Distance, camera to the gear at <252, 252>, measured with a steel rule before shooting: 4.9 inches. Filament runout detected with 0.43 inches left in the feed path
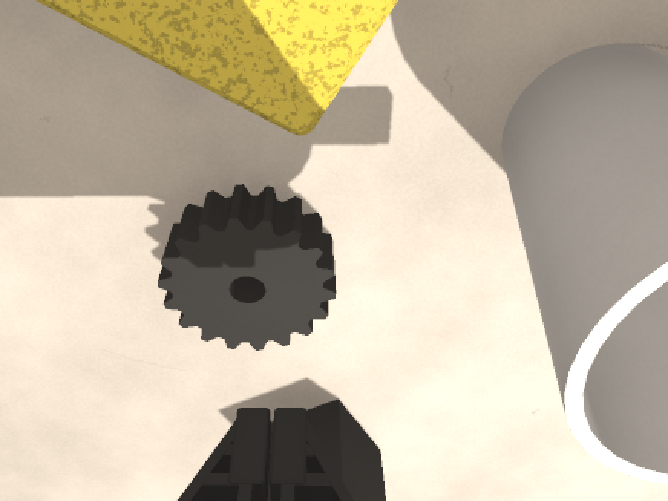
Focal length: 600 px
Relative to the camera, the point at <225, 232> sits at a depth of 4.8 inches.
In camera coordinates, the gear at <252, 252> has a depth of 4.9 inches.
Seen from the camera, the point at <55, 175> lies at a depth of 4.9 inches.
